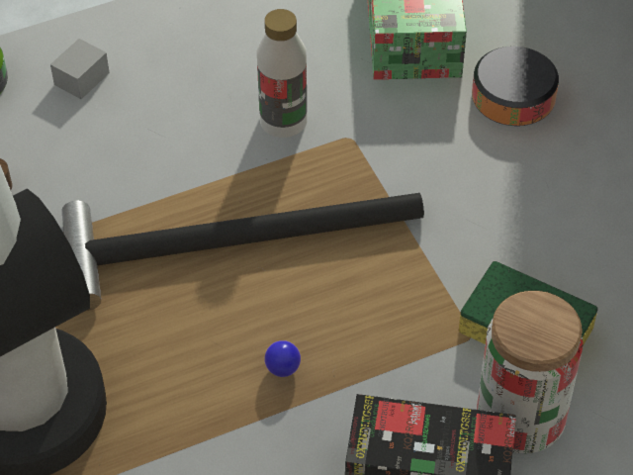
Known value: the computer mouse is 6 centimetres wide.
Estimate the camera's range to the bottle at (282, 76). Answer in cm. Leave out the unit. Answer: 151
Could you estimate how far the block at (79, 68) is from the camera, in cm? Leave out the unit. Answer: 159
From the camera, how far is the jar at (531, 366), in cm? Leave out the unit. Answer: 125
